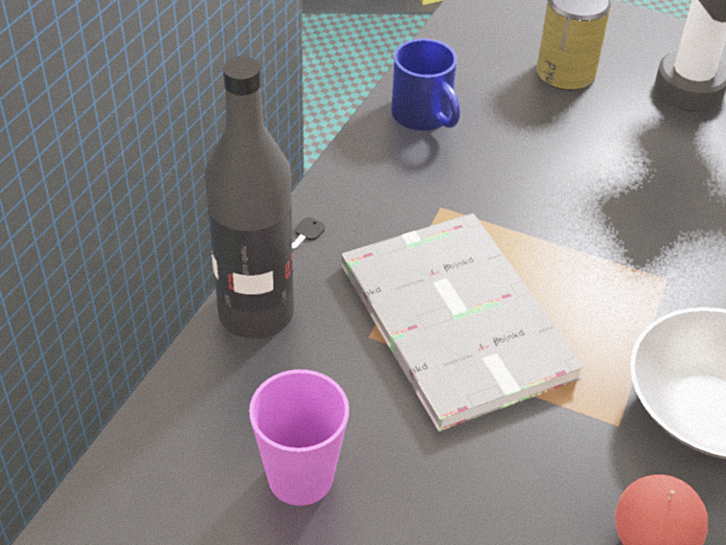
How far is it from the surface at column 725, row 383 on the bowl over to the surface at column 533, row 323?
Approximately 0.189 m
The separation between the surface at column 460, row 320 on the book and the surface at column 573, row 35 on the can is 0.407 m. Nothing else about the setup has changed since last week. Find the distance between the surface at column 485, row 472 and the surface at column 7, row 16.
Approximately 0.644 m
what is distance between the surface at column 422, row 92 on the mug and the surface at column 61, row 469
Approximately 0.748 m
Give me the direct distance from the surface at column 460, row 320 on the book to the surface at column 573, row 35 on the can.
0.407 m
